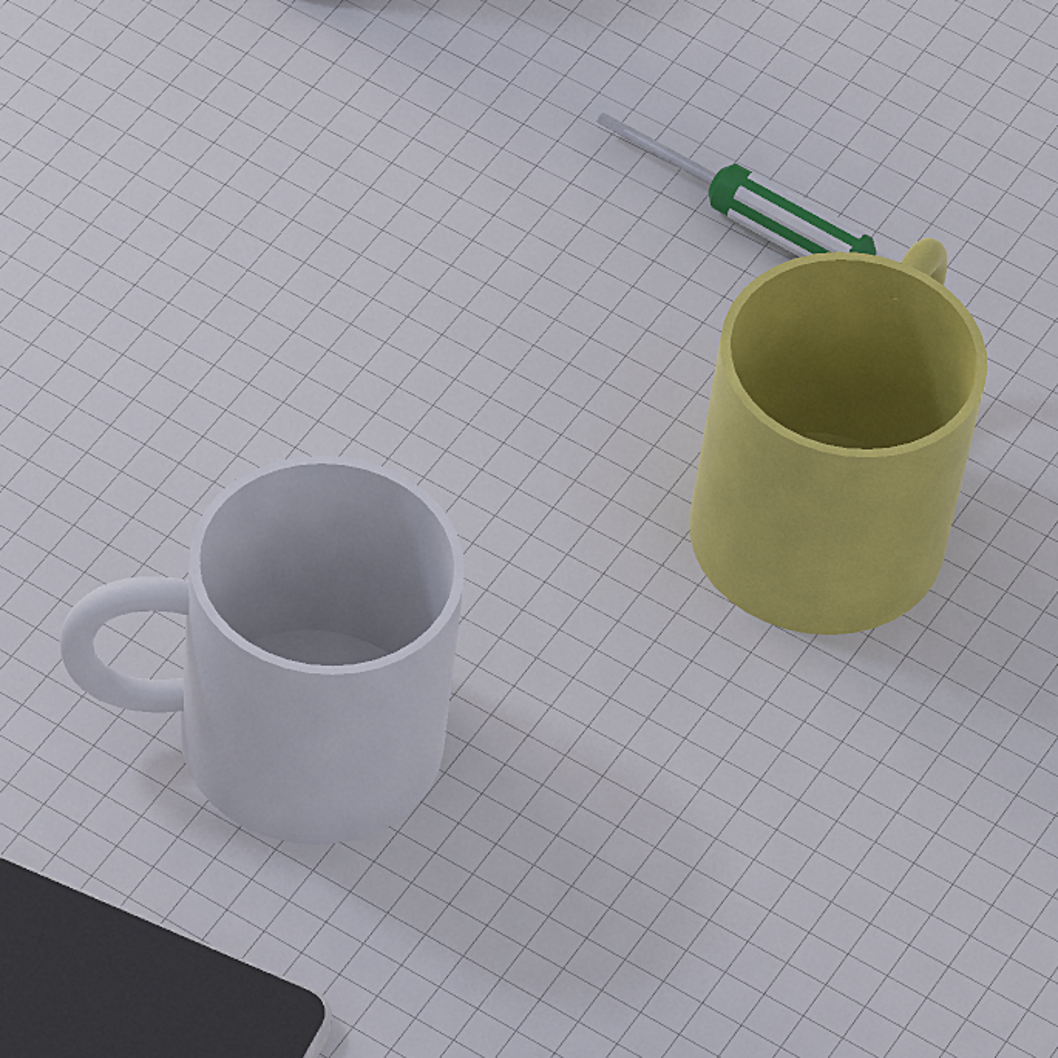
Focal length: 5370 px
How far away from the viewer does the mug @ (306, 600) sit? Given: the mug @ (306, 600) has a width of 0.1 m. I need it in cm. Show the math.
True span = 10.0 cm (your figure)
Opposite edges: (193, 537), (440, 755)
Apparent span = √((440 - 193)² + (755 - 537)²) = 329 px
Distance from the camera = focal length × true span / apparent span = 5370 × 10.0 / 329 = 163.2 cm
